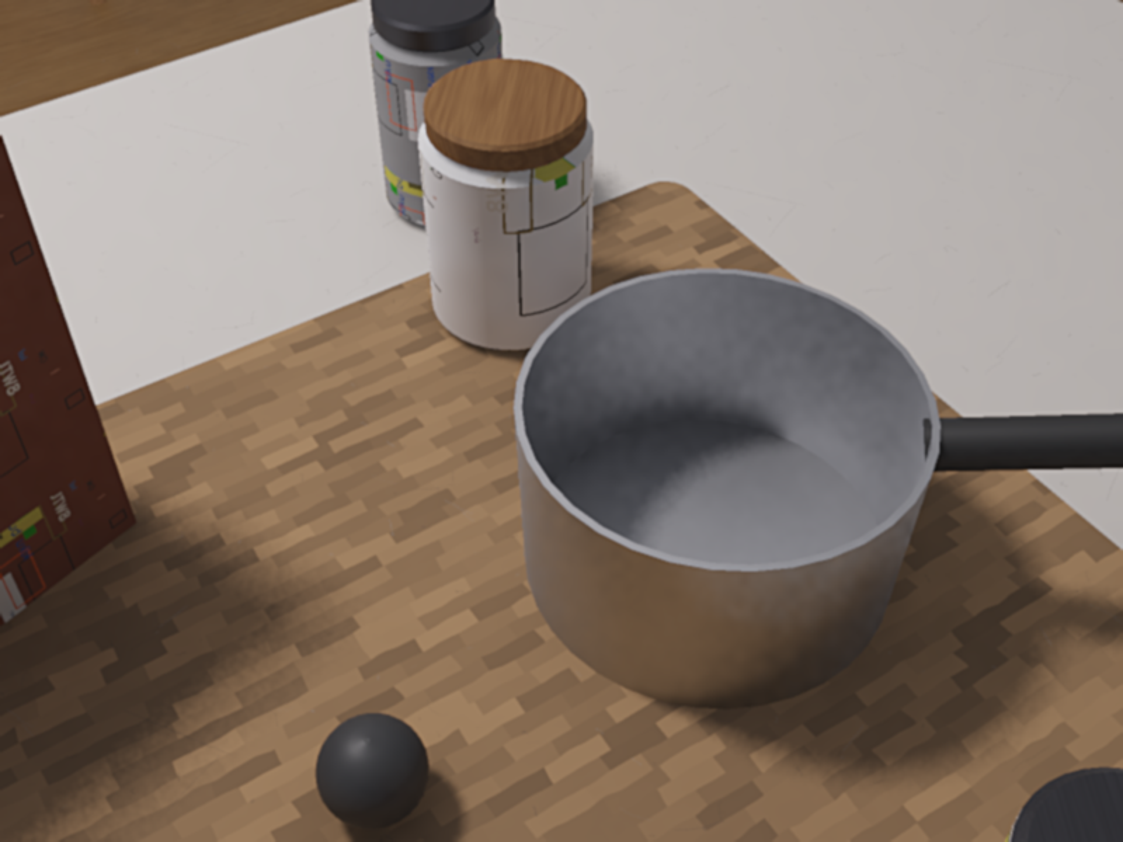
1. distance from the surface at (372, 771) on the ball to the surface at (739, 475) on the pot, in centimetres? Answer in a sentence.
That's roughly 23.6 cm.
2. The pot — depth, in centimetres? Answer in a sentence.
I'd say 64.2 cm.
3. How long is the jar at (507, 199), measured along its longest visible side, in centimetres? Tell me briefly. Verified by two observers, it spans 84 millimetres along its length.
8.4 cm.
